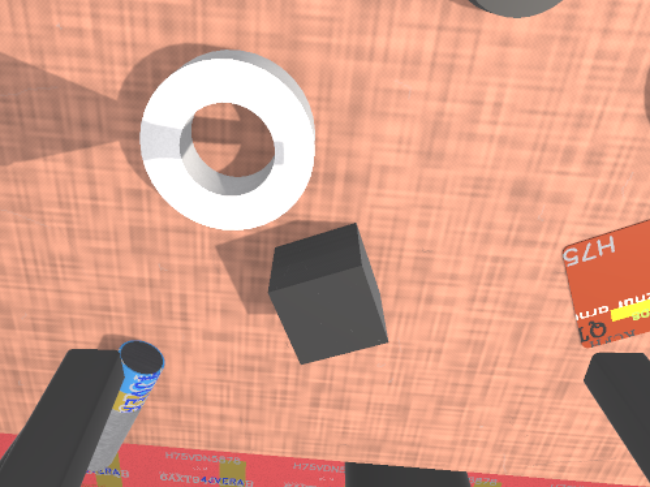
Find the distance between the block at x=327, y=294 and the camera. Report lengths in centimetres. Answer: 18.9 cm
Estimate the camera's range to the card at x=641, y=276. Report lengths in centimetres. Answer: 22.5 cm
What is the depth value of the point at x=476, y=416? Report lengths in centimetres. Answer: 26.1 cm
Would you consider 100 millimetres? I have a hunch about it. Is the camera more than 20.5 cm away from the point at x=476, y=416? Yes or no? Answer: yes
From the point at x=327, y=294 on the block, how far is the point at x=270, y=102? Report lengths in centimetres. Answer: 6.7 cm
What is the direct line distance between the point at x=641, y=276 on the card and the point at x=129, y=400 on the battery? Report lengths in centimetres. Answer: 21.9 cm
